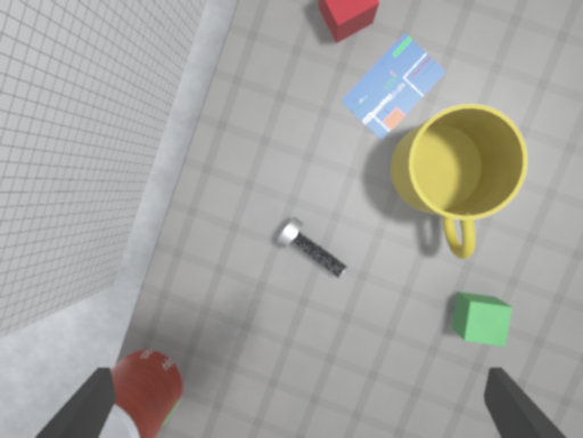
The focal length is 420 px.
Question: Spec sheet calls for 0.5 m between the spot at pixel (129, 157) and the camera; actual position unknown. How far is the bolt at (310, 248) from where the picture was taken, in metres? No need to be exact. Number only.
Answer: 0.39

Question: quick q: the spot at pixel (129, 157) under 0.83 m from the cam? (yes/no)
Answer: no

